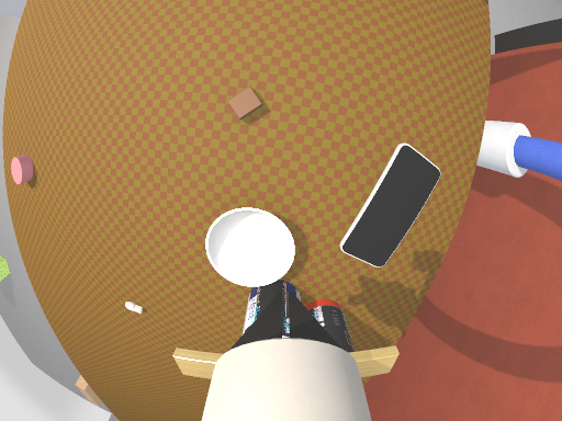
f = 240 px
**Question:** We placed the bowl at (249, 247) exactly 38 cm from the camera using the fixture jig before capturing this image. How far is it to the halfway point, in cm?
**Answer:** 19

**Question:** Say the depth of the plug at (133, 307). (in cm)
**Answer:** 42.6

